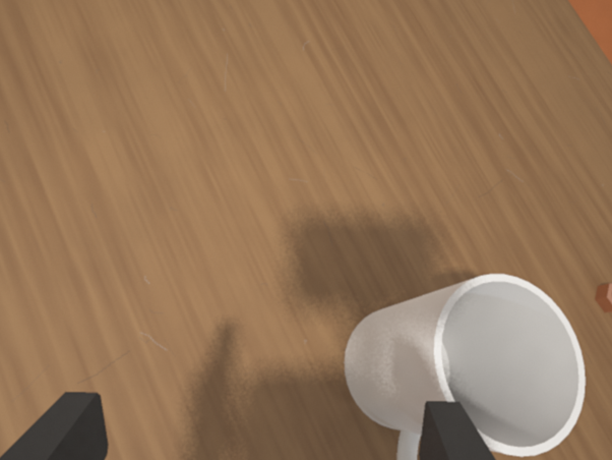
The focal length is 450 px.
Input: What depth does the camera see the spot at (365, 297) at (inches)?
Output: ~10.9 in
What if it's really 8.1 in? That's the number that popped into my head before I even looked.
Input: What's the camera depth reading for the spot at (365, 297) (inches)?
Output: ~10.9 in
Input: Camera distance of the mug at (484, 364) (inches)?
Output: ~9.6 in
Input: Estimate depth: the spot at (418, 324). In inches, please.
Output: ~7.5 in
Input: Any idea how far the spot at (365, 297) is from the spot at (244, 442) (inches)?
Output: ~4.2 in
